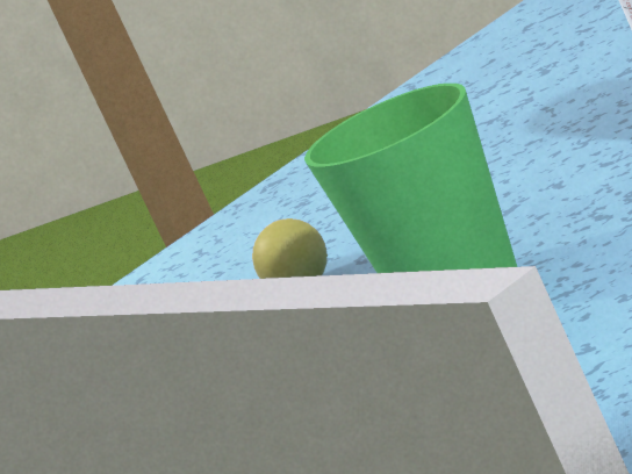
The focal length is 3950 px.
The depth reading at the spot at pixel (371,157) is 190 cm.
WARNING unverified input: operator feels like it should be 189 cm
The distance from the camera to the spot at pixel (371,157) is 190 cm.
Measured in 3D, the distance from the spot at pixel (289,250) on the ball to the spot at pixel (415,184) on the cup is 17 cm.
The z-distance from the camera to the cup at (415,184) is 191 cm.
